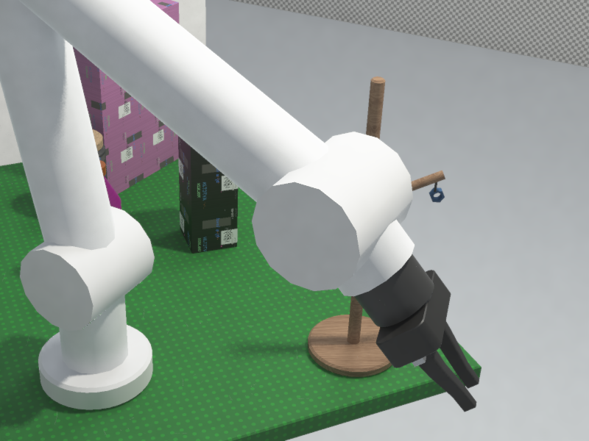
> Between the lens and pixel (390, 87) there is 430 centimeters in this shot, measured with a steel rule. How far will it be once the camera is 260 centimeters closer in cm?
170
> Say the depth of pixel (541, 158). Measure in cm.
377.1
